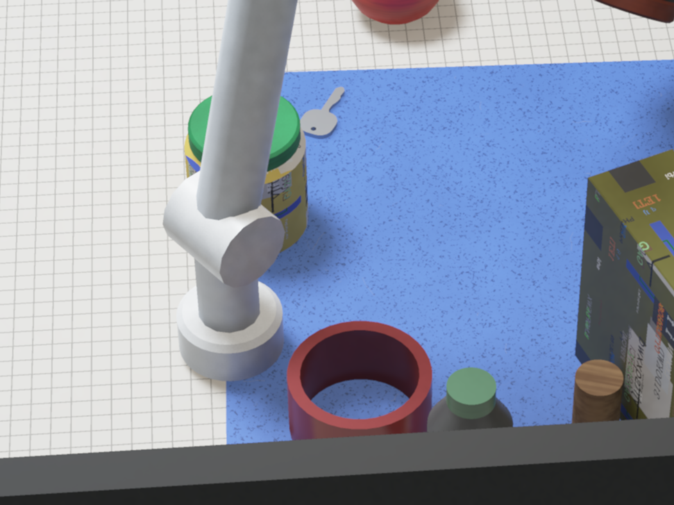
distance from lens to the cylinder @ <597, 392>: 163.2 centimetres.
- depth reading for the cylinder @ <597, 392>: 163.2 centimetres
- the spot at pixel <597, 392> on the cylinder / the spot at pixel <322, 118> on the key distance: 35.6 centimetres
